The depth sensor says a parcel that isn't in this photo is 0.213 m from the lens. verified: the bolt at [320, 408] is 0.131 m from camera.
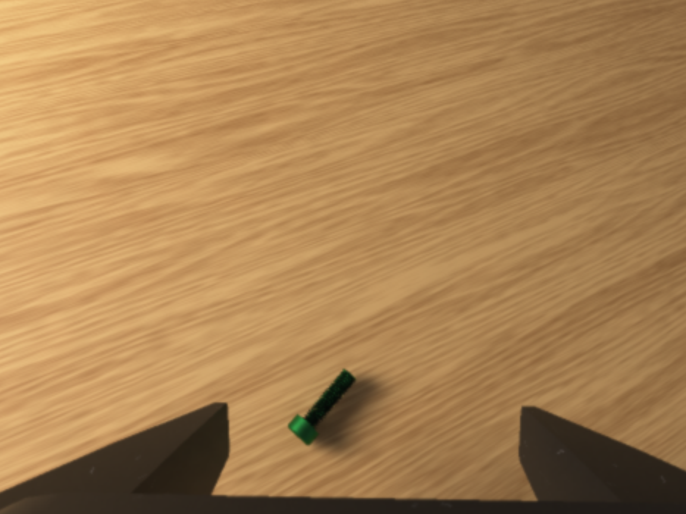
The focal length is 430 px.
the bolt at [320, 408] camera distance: 0.131 m
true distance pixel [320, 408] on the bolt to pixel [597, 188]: 0.15 m
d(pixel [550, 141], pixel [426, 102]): 0.059 m
